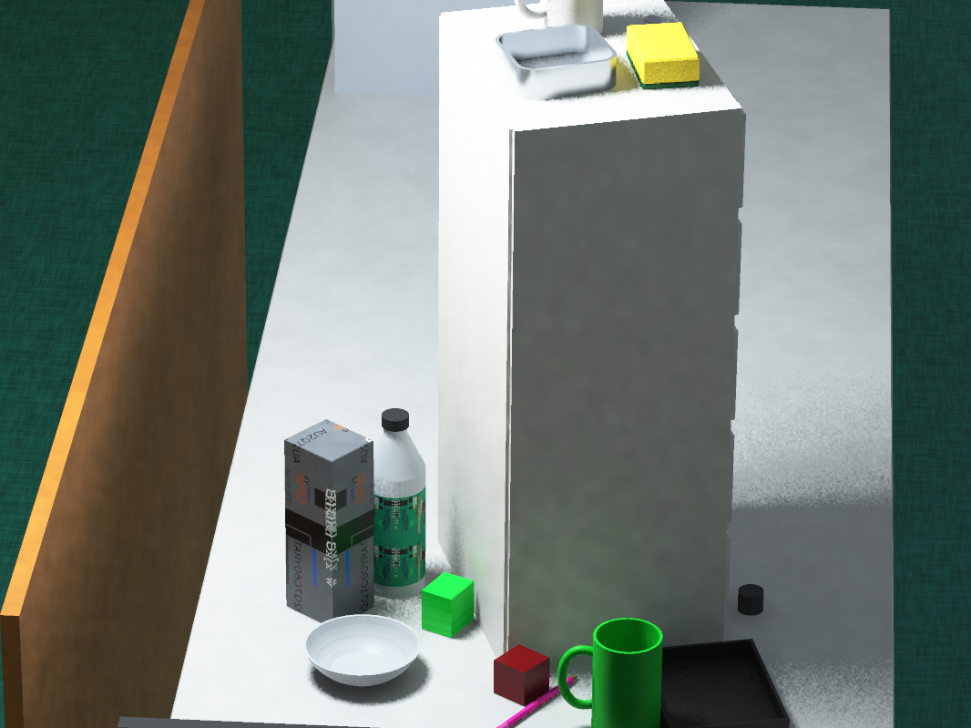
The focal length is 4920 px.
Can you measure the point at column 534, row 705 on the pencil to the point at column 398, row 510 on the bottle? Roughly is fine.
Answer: ~0.3 m
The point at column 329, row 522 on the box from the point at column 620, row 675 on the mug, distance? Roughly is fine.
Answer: ~0.4 m
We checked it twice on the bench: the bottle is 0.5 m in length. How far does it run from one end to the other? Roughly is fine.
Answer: 0.5 m
